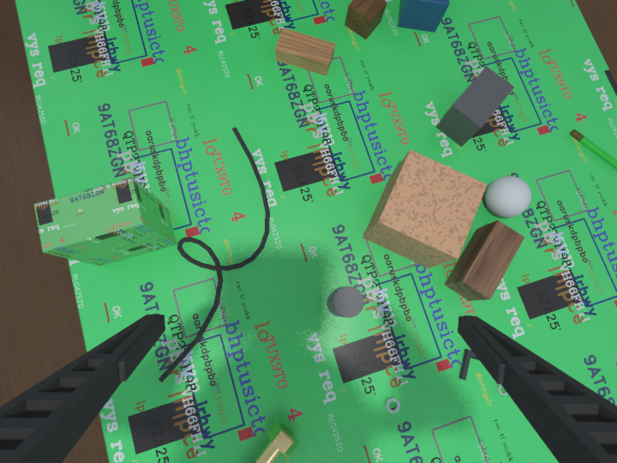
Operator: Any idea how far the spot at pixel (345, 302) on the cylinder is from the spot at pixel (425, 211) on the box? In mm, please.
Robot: 105
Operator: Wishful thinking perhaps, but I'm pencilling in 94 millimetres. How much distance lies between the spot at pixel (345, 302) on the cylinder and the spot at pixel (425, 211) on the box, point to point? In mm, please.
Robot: 105
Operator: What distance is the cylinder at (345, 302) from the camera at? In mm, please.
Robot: 346
